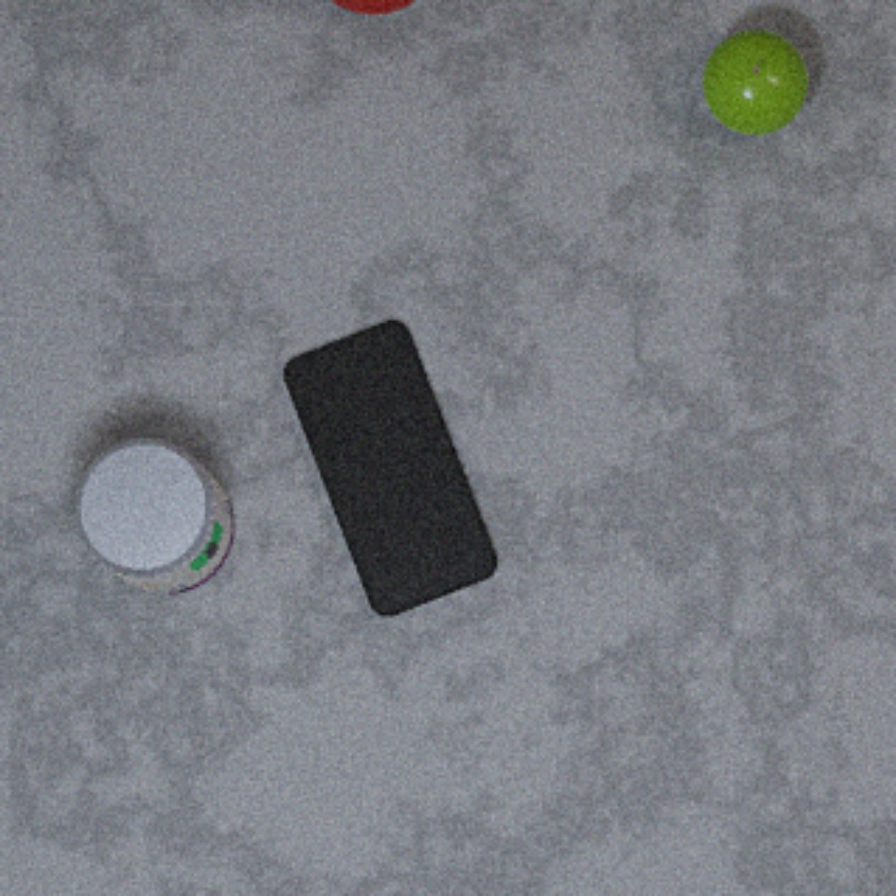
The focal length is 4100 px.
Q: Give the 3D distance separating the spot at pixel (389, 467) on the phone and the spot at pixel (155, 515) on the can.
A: About 0.16 metres.
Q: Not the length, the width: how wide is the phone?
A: About 0.07 metres.
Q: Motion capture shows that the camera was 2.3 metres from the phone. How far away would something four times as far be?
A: 9.2 metres.
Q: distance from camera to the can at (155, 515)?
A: About 2.19 metres.
